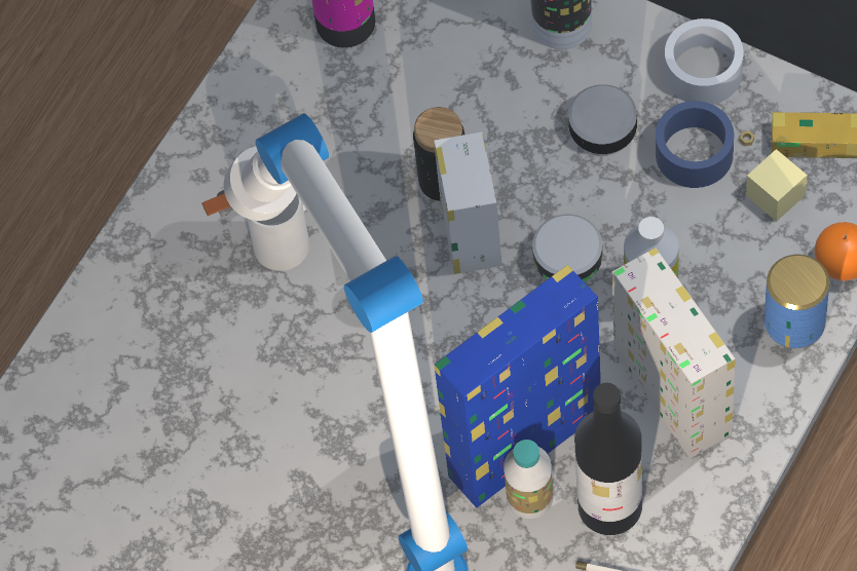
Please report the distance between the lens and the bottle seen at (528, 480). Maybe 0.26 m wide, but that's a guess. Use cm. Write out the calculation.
Actual span: about 5.2 cm
Opposite edges: (505, 480), (551, 477)
Span in pixels = sqrt((551 - 505)^2 + (480 - 477)^2) = 46 px
Focal length: about 3450 px
Distance from the camera = focal length * actual span / span in pixels = 3450 * 5.2 / 46 = 390.0 cm
